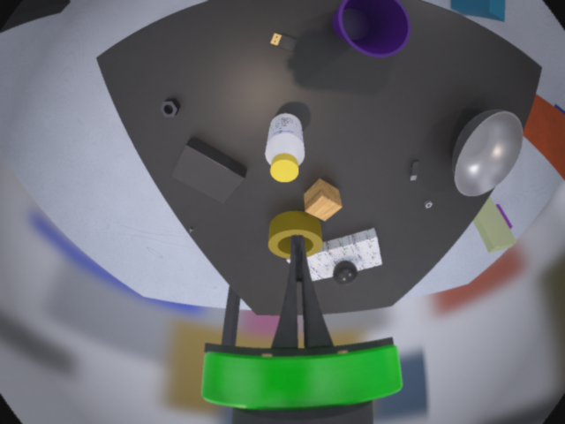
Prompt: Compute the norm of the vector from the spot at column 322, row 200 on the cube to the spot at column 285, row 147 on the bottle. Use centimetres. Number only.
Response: 14.1

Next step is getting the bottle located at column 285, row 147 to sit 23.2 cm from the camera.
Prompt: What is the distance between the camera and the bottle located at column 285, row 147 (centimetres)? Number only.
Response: 21.9

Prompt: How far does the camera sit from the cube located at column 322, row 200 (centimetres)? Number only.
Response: 33.5

